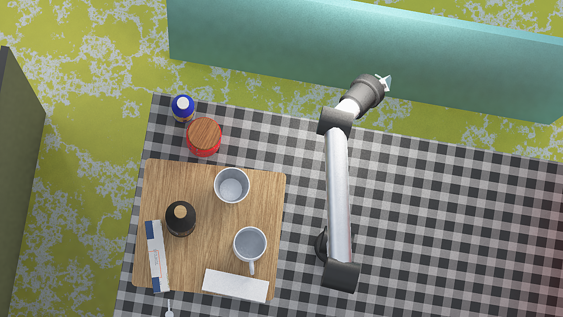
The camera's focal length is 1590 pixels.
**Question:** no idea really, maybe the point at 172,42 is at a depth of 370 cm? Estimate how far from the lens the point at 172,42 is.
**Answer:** about 473 cm

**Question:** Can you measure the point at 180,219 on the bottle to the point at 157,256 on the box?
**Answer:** about 25 cm

